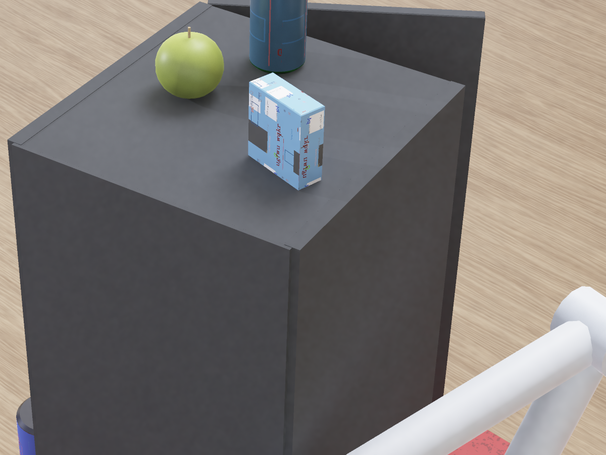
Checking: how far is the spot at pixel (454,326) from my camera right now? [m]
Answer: 3.1 metres
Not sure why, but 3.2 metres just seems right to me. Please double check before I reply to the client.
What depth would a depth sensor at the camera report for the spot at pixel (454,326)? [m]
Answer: 3.1 metres
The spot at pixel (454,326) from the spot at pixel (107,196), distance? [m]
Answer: 1.8 metres
